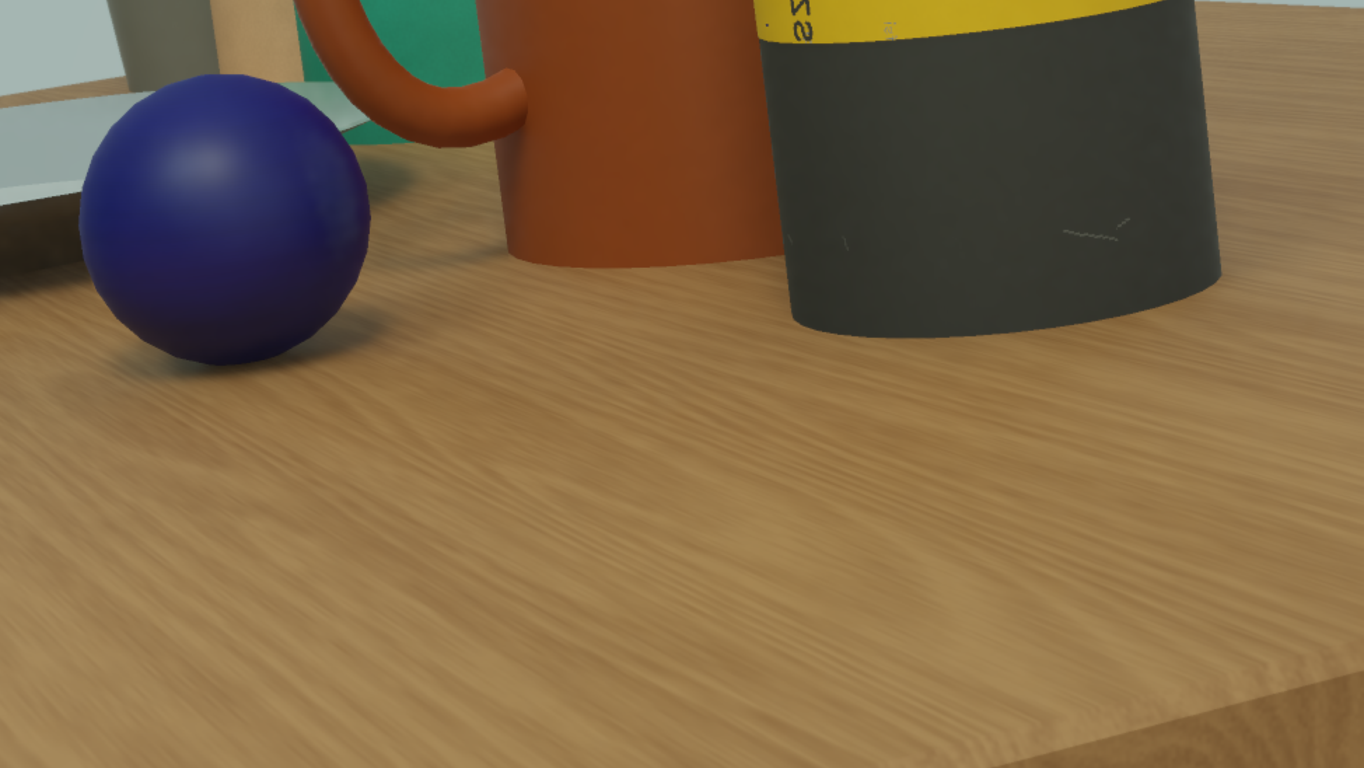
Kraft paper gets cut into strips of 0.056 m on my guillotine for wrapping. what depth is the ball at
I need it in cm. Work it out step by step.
Physical size ≈ 4.2 cm
Opposite edges: (79, 220), (370, 220)
Apparent size = 370 − 79 = 291 px
Focal length ≈ 3120 px
Distance from the camera = focal length × physical size ÷ apparent size = 3120 × 4.2 ÷ 291 = 45.0 cm
